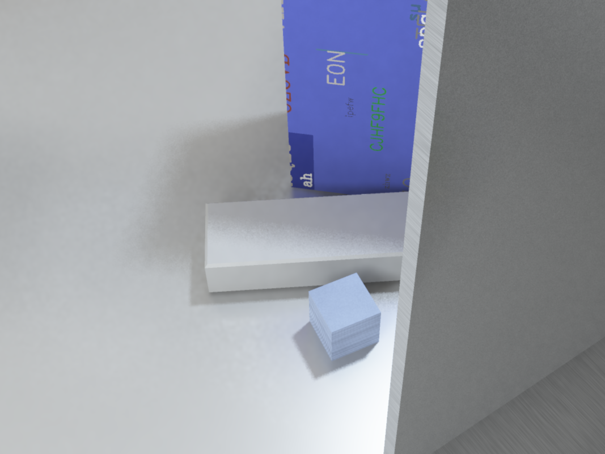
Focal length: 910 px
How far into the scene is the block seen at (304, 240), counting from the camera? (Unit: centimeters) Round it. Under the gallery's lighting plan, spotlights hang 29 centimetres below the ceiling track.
44
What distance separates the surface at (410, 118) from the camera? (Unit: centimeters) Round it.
44
